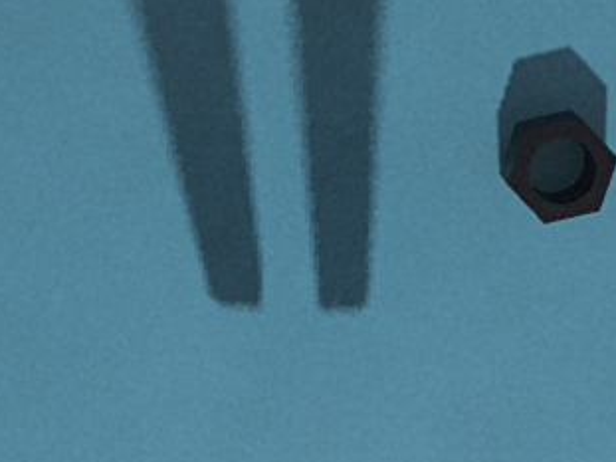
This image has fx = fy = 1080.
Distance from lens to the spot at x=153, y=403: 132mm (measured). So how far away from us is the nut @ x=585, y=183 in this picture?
120mm.
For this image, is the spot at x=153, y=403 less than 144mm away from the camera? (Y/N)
Y.
